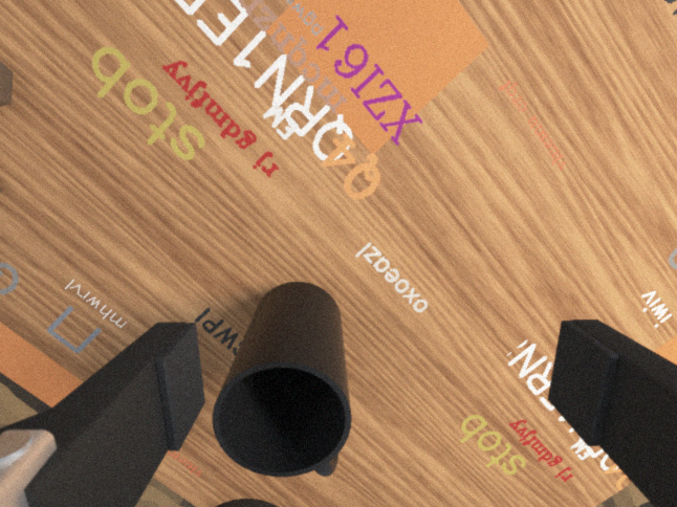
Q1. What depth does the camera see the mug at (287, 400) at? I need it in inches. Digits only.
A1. 8.9

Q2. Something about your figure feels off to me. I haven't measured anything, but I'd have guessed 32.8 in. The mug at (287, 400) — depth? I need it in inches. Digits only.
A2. 8.9

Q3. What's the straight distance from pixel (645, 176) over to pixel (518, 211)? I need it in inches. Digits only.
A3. 3.7

